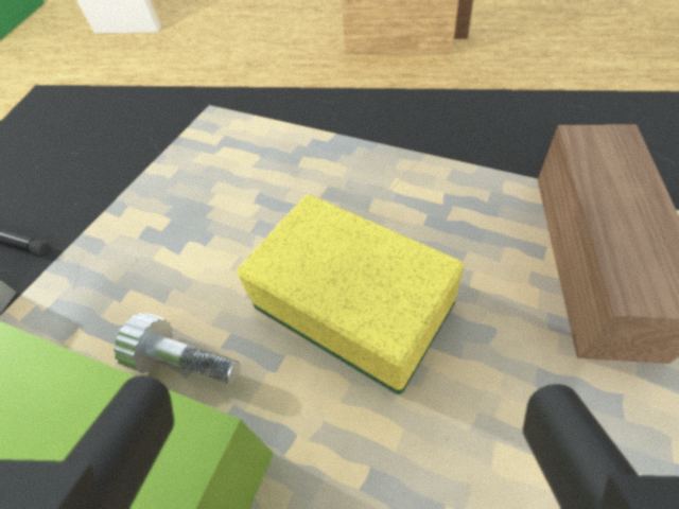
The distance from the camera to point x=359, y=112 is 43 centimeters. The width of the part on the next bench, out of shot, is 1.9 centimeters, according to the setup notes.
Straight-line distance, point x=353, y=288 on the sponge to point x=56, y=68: 298.3 centimeters.
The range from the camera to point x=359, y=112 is 43 centimeters.
